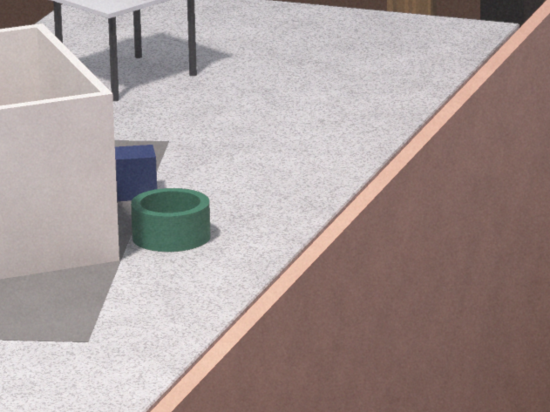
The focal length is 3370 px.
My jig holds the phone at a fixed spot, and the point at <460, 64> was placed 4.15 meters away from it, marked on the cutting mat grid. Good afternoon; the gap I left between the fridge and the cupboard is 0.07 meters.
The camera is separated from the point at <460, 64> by 4.15 meters.
